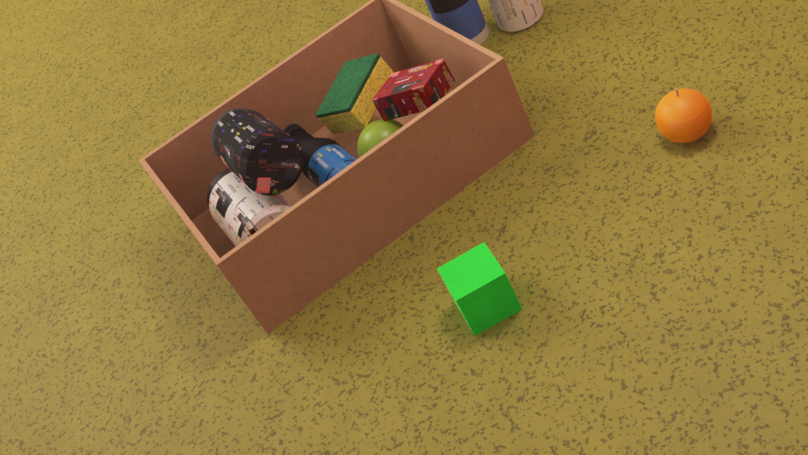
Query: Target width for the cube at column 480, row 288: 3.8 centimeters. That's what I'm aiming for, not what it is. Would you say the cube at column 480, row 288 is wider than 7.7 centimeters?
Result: No
